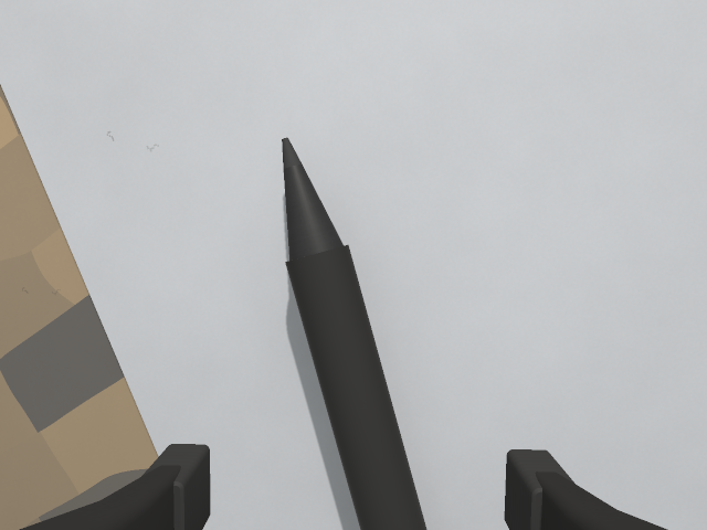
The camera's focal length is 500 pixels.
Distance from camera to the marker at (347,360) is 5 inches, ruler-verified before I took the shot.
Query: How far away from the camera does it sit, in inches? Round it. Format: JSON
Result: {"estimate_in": 5}
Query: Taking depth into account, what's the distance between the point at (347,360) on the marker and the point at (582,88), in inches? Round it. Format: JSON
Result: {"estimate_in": 4}
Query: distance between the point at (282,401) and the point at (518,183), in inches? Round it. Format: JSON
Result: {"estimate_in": 4}
